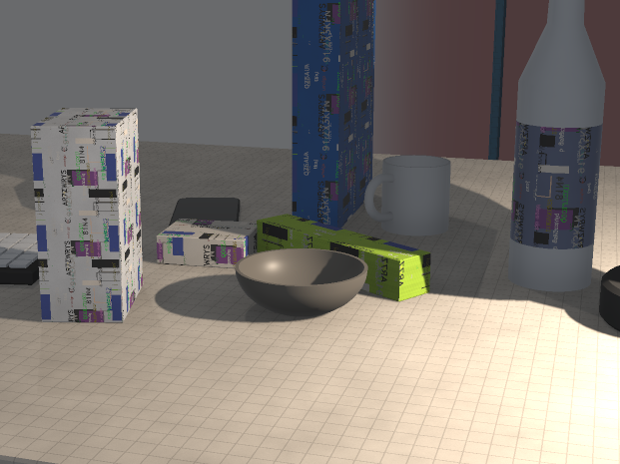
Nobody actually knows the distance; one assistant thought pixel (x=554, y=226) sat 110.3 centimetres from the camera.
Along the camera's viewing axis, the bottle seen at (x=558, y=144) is 92.9 centimetres out.
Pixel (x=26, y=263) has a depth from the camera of 97.6 centimetres.
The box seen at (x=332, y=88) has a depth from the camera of 112.1 centimetres.
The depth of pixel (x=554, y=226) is 94.7 centimetres.
